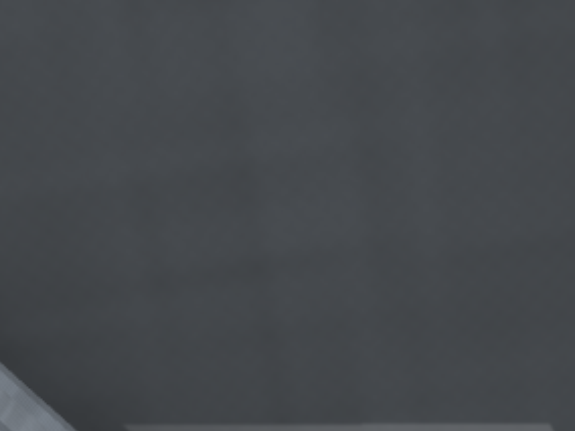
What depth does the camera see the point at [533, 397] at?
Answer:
13.4 cm
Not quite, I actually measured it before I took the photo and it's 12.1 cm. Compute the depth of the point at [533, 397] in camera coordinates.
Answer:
12.1 cm
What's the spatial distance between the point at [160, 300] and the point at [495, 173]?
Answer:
3.6 cm
